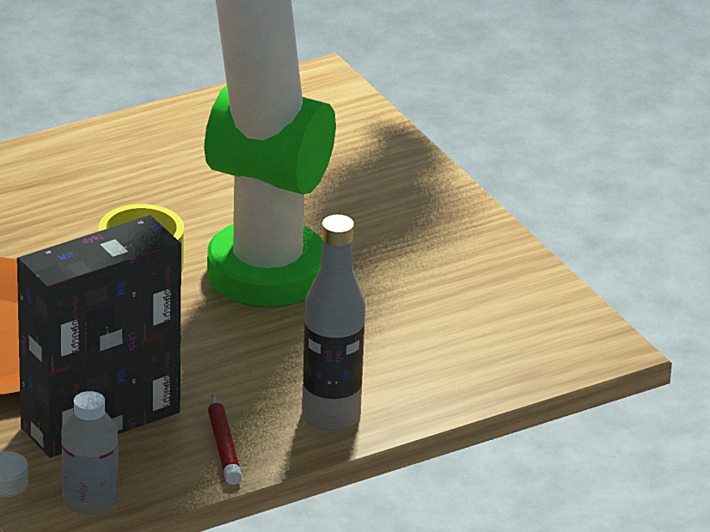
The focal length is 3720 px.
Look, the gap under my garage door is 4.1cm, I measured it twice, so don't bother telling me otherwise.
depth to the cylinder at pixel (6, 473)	365cm.
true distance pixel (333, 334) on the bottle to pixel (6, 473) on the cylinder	35cm.
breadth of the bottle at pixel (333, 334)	6cm.
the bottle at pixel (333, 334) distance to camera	369cm.
